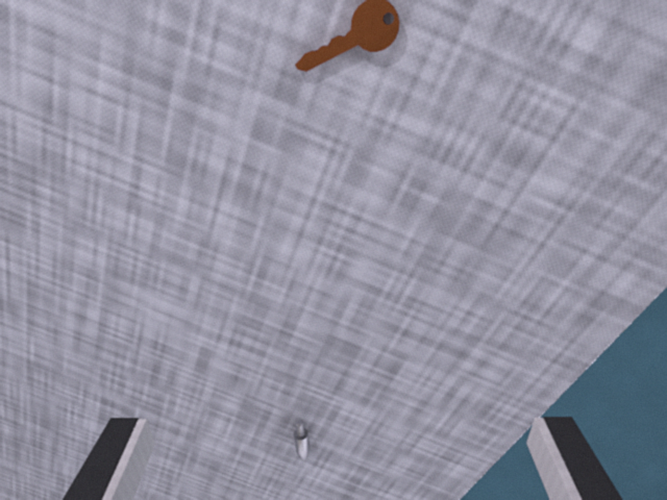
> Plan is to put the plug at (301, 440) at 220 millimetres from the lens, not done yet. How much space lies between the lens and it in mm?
That's 281 millimetres.
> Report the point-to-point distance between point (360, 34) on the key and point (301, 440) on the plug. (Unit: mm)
That's roughly 232 millimetres.
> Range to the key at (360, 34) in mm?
169 millimetres.
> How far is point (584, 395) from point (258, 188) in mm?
I'd say 1077 millimetres.
